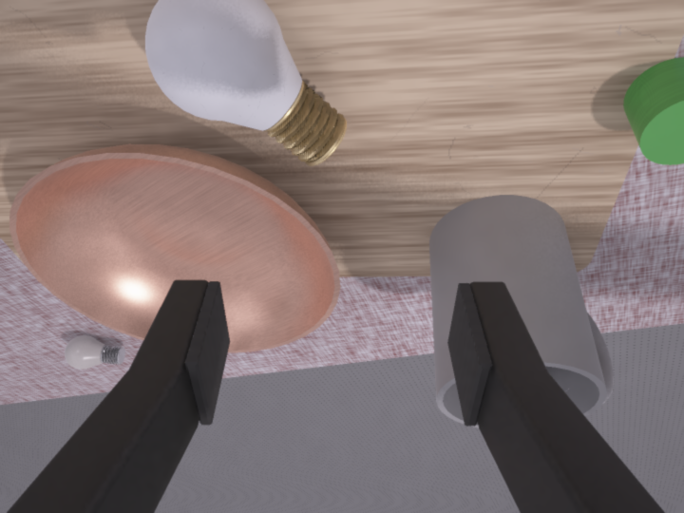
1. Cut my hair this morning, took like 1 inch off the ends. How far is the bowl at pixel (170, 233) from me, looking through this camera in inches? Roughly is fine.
About 12 inches.
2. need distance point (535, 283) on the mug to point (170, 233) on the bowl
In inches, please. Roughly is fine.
8 inches
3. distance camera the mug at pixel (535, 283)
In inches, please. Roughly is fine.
It's roughly 10 inches from the lens.
